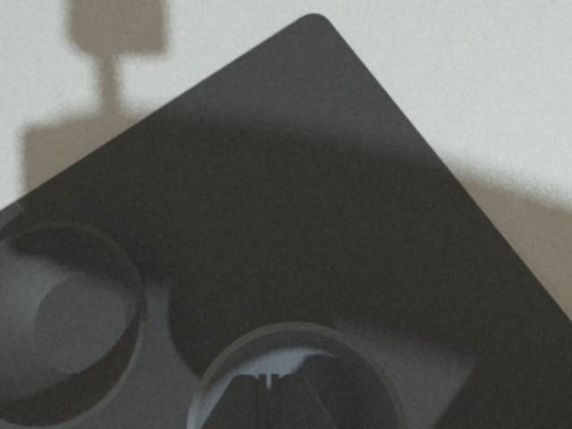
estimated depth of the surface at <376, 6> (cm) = 30
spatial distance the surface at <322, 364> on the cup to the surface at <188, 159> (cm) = 14
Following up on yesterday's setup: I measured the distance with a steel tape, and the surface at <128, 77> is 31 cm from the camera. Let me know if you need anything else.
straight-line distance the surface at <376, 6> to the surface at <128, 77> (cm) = 16
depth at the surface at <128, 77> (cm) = 31
